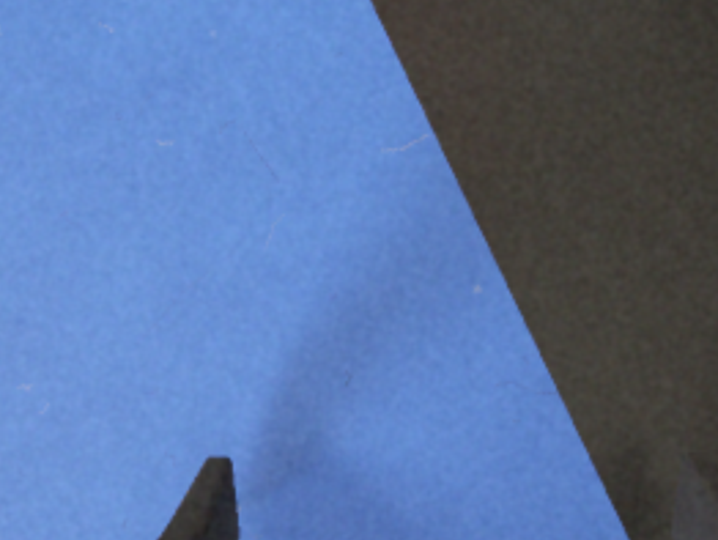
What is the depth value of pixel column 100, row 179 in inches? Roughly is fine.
approximately 6 in
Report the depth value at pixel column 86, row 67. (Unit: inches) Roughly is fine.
approximately 6 in
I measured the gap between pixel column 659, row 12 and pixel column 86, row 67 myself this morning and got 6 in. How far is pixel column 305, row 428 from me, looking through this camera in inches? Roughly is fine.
approximately 6 in
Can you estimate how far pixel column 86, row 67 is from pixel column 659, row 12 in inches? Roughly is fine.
6 in
